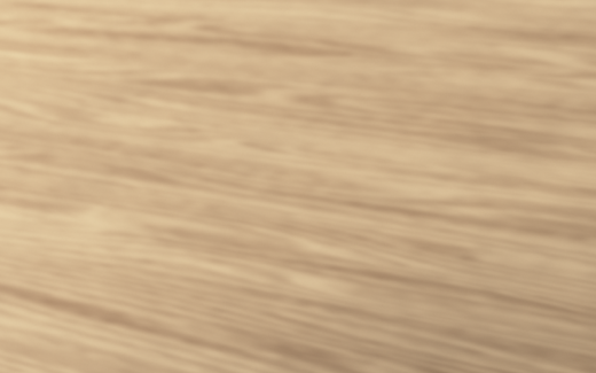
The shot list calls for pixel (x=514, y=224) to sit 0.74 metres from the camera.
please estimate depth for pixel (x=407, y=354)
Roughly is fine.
0.83 metres
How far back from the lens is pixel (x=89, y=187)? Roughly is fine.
1.05 metres
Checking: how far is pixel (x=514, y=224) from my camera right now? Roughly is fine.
0.9 metres
